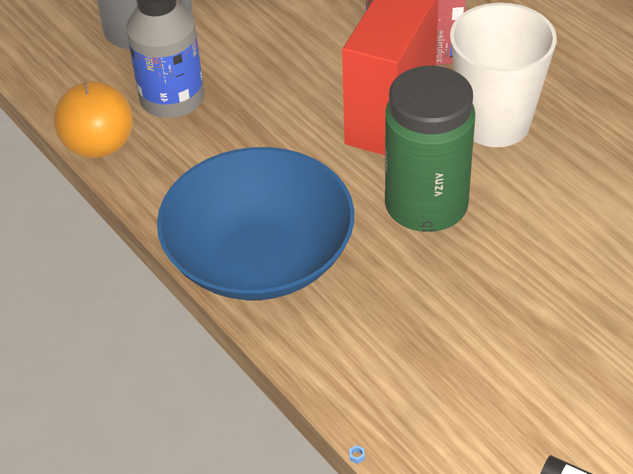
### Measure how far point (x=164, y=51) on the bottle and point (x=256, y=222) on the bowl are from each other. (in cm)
Roughly 15.4 cm

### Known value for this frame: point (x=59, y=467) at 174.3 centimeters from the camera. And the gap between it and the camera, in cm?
174.3 cm

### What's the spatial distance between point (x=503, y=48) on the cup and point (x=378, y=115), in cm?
Roughly 11.8 cm

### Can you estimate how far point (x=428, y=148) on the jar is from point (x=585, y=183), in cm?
Roughly 16.4 cm

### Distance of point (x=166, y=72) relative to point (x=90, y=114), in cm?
Roughly 7.2 cm

